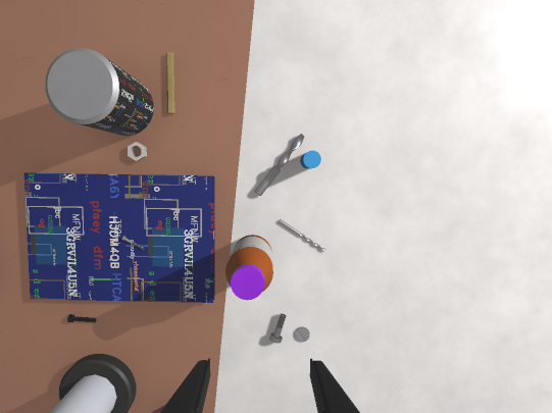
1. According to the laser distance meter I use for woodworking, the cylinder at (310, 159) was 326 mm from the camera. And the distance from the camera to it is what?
Based on your figure, 326 mm.
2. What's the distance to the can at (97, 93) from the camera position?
The camera is 262 mm from the can at (97, 93).
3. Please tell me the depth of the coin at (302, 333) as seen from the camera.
The camera is 369 mm from the coin at (302, 333).
